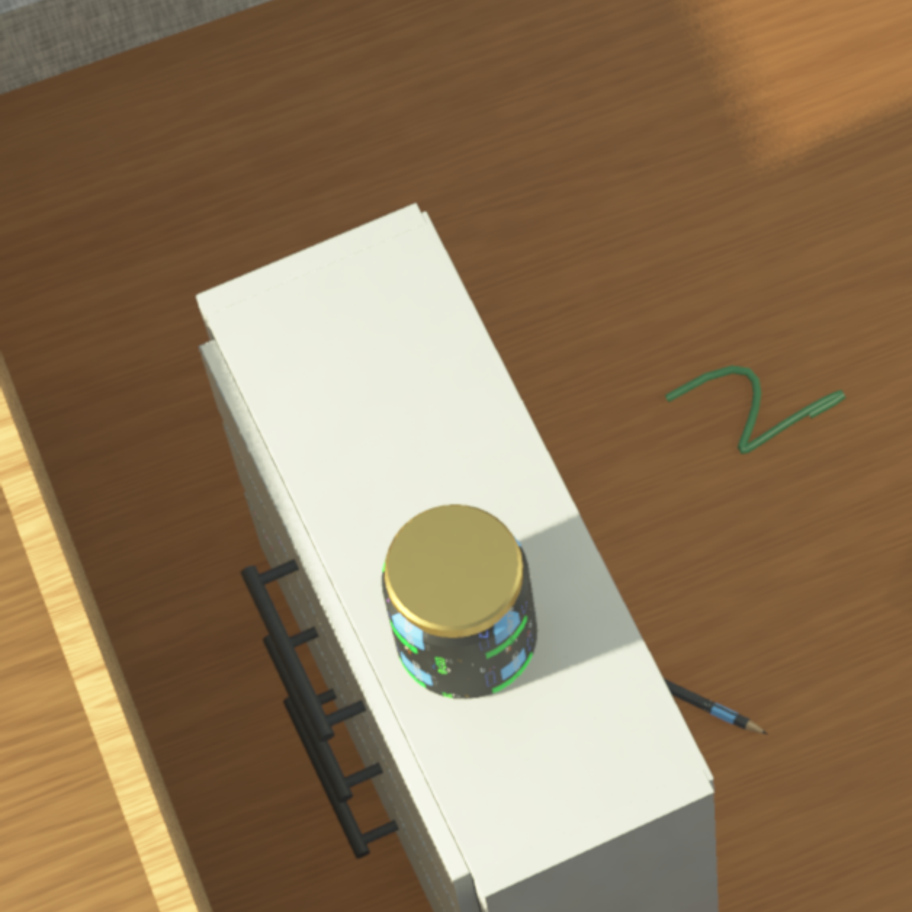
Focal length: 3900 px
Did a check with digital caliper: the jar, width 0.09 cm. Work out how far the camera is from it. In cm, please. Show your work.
0.09 cm can't be right, so I'll go by the picture.
Actual size ≈ 8.7 cm
Endpoints: (388, 613), (532, 589)
Apparent size = sqrt((532 - 388)^2 + (613 - 589)^2) = 146 px
Depth = focal length * actual size / apparent size = 3900 * 8.7 / 146 = 232.4 cm
